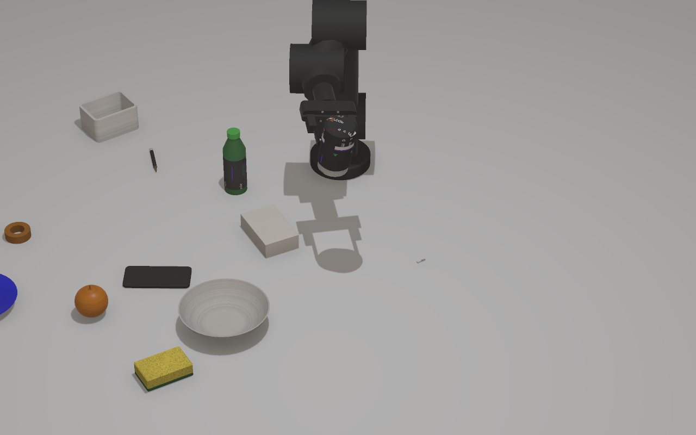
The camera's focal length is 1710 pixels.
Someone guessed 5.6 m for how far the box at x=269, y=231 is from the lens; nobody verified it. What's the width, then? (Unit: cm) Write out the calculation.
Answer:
Depth ~ 381.9 cm
Endpoints: (254, 243), (285, 218)
Apparent span = sqrt((285 - 254)**2 + (243 - 218)**2) = 40 px
Actual span = depth * apparent span / focal length = 381.9 * 40 / 1710 = 8.9 cm
